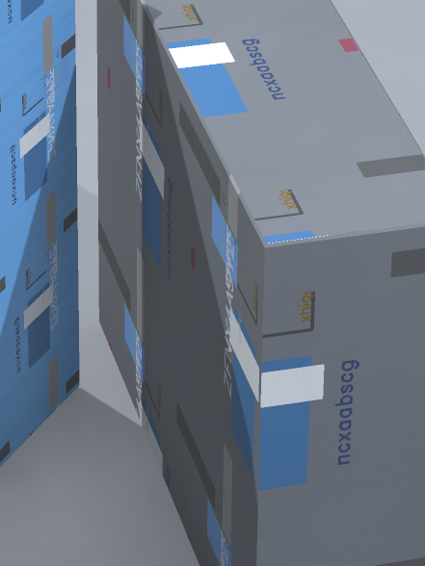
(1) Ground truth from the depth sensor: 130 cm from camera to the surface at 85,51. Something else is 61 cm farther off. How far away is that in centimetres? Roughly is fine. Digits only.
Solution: 191
